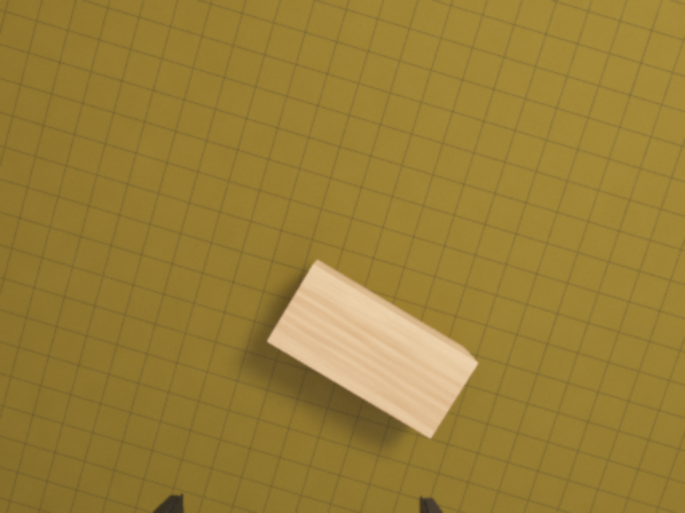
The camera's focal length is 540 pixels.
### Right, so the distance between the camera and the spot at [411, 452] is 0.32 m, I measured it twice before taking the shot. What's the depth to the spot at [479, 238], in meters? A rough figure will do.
Approximately 0.31 m.

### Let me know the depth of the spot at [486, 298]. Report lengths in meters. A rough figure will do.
Approximately 0.31 m.

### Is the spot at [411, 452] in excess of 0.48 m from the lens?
No.

